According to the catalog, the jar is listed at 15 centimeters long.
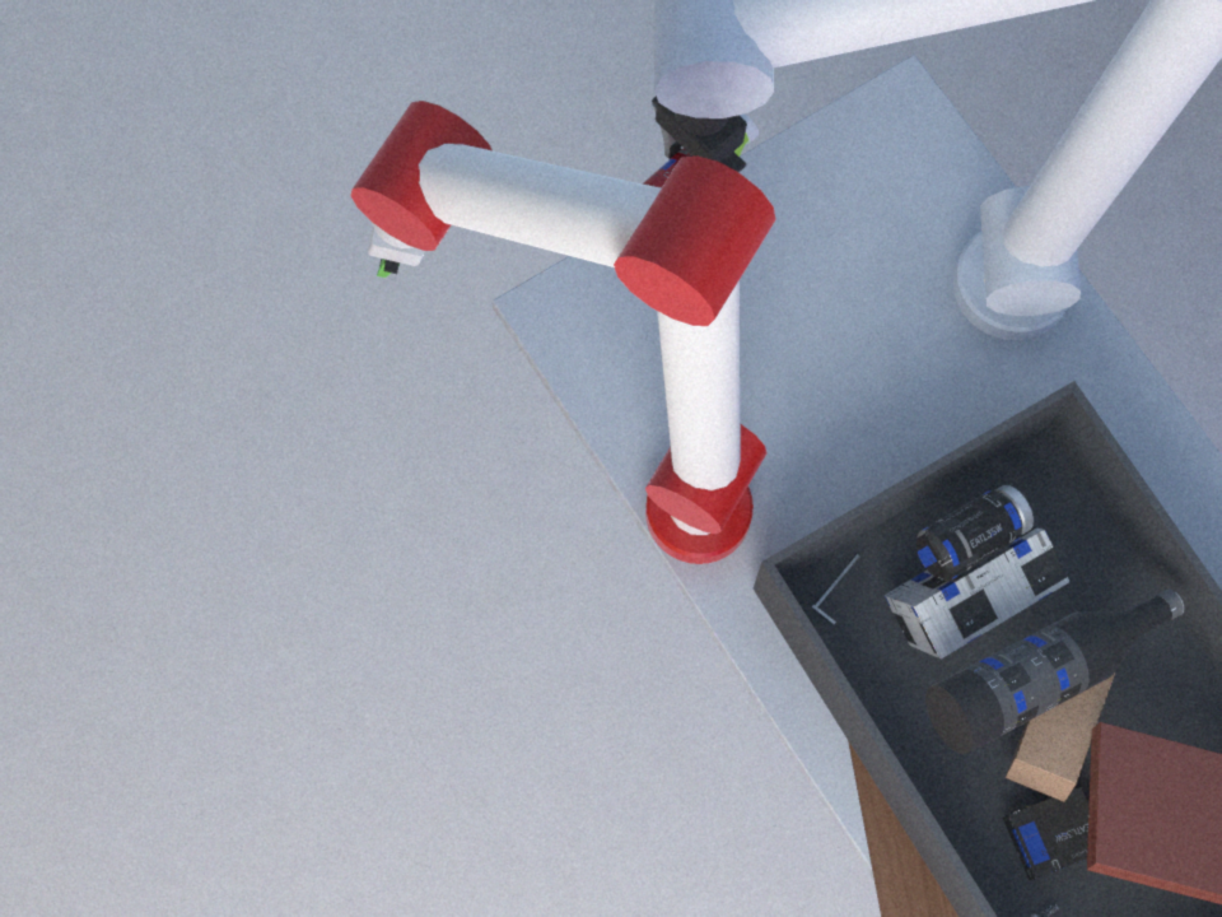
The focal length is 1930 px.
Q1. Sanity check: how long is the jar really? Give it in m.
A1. 0.15

